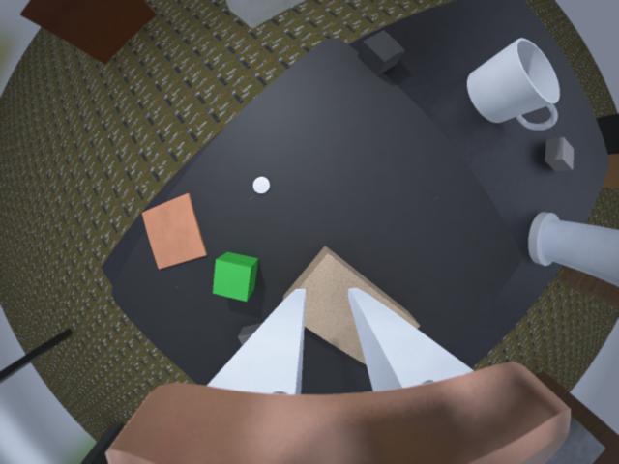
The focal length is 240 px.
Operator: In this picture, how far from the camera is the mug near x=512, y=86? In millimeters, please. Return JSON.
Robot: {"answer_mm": 175}
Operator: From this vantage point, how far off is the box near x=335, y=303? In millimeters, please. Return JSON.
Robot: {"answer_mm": 241}
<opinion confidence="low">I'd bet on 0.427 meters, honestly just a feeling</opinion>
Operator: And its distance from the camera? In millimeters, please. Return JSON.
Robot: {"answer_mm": 241}
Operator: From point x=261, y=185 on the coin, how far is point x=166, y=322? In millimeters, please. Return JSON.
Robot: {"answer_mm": 240}
